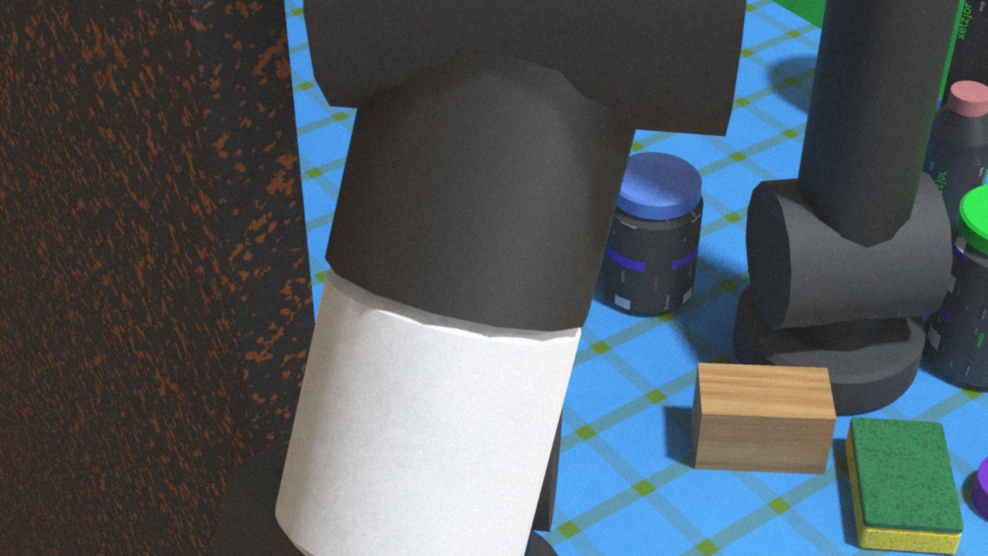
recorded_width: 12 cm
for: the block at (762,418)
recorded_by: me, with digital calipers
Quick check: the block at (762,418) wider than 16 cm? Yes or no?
no
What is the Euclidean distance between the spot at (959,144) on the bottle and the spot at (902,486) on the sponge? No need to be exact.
approx. 43 cm
